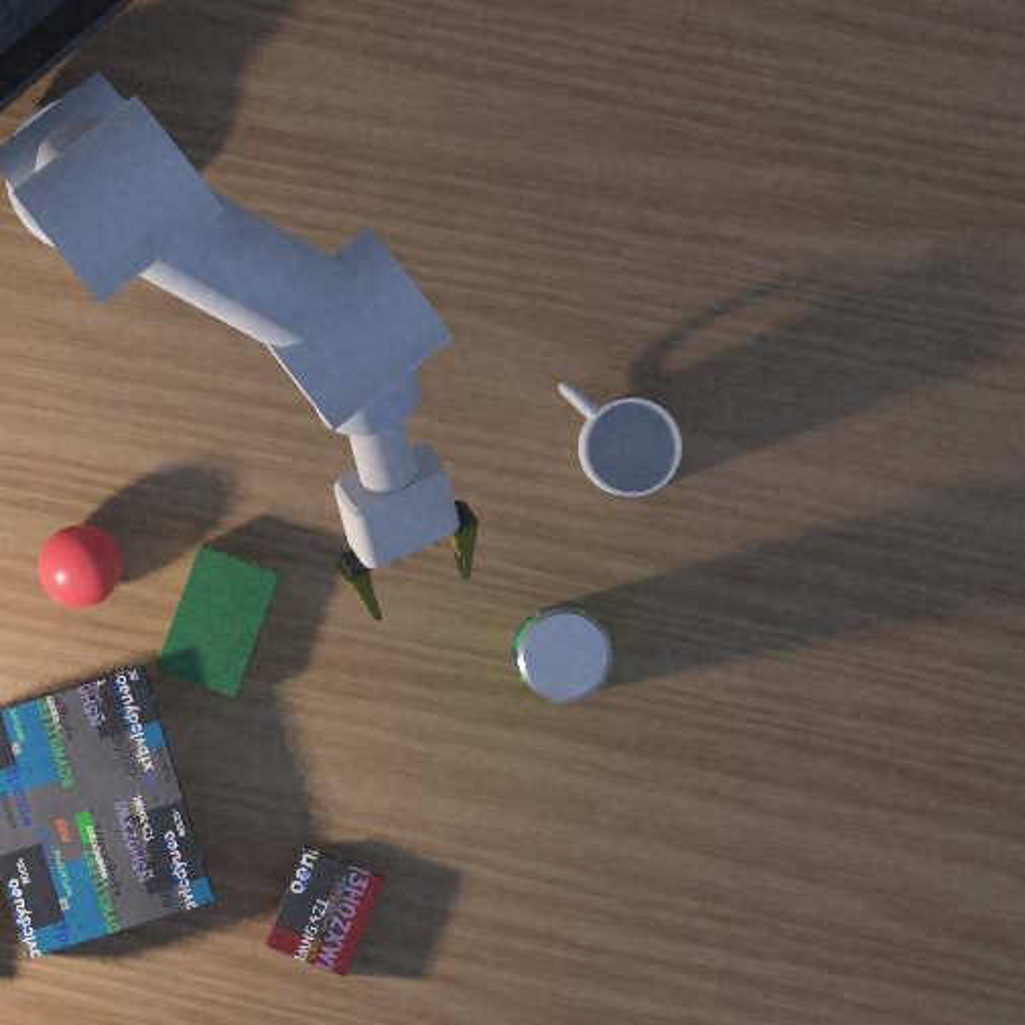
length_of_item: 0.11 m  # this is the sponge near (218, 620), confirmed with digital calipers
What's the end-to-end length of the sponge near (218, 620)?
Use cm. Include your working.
Physical size = 11.0 cm (as stated)
So the length is 11.0 cm.
